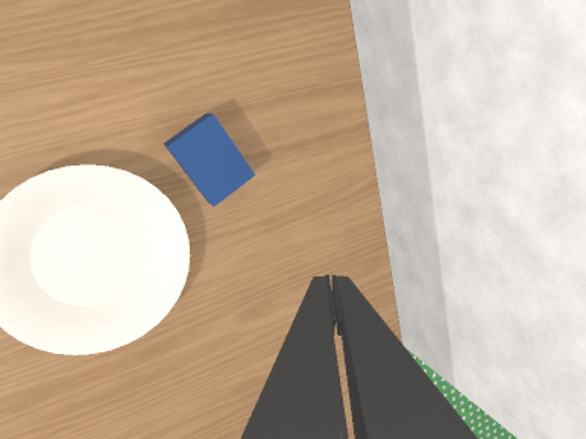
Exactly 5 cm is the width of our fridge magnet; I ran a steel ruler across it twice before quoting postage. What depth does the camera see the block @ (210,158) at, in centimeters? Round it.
42
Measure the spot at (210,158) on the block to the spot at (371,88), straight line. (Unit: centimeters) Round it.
52
